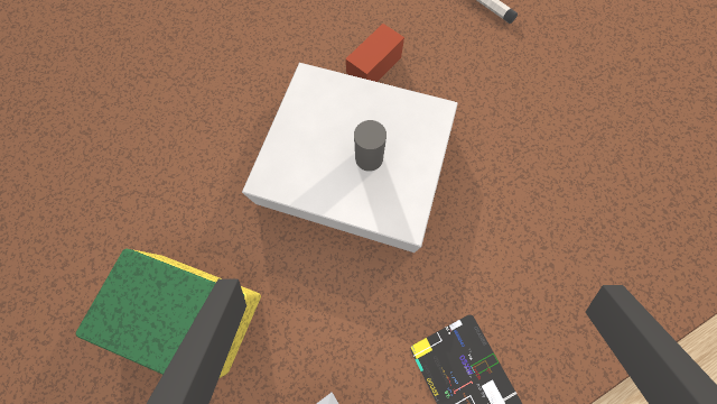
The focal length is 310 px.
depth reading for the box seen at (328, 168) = 23.4 cm
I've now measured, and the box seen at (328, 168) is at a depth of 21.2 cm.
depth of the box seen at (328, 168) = 21.2 cm
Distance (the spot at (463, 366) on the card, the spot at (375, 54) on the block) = 23.8 cm
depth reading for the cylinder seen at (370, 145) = 18 cm
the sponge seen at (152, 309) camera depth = 18 cm
